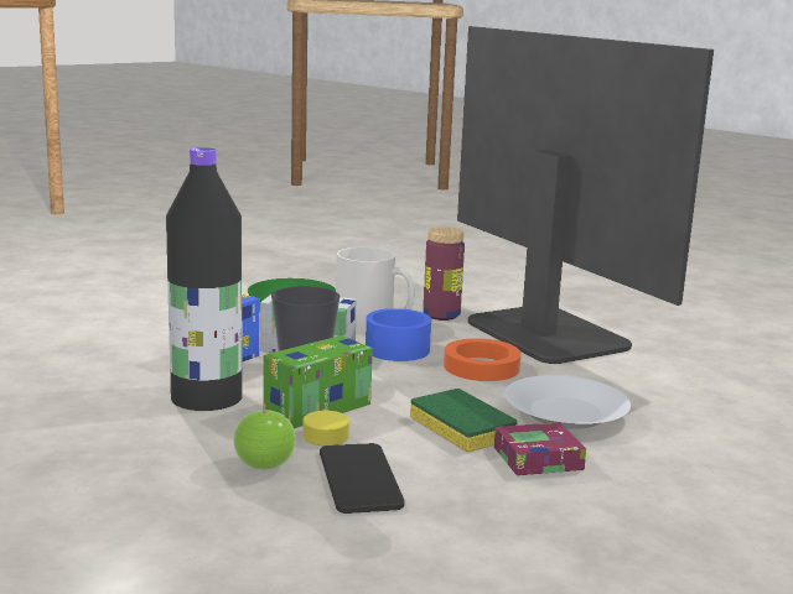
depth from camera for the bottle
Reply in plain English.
The camera is 1.198 m from the bottle.
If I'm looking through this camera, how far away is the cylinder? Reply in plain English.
Around 1.156 m.
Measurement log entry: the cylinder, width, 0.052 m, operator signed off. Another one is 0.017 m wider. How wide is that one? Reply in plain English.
That comes to 0.069 m.
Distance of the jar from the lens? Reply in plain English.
The camera is 1.589 m from the jar.
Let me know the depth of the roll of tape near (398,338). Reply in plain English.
The depth is 1.424 m.
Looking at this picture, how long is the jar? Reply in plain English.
0.146 m.
